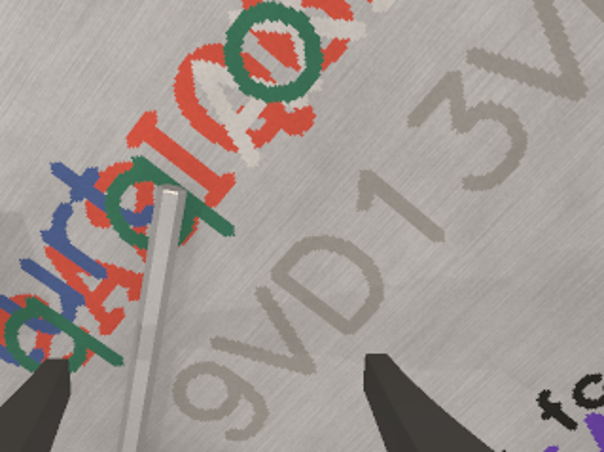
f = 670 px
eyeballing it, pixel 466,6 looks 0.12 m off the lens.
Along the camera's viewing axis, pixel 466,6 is 0.139 m out.
